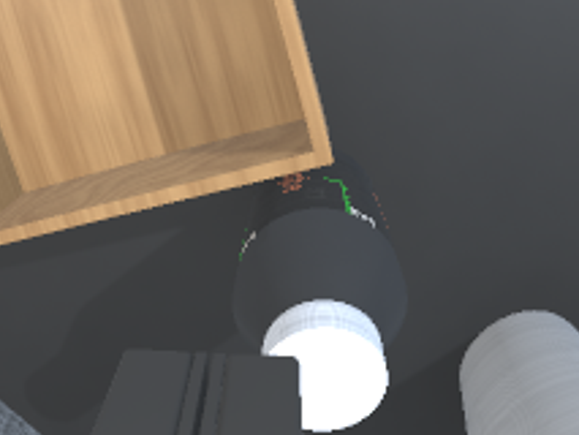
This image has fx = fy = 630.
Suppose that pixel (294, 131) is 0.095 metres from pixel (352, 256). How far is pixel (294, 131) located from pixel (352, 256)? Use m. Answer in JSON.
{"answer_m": 0.095}
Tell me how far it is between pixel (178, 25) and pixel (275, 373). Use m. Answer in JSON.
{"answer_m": 0.215}
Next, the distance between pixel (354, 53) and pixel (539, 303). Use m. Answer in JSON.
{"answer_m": 0.177}
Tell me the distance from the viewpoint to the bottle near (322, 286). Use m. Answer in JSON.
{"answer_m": 0.197}
